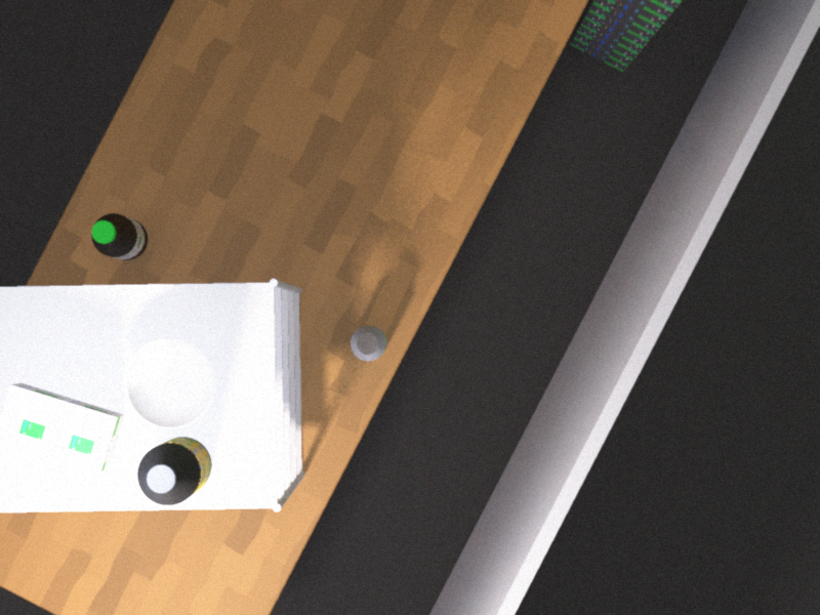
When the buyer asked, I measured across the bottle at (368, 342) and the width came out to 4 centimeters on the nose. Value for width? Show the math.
Actual span: about 4.0 cm, as given
No estimate is needed, so the answer is 4.0 cm.
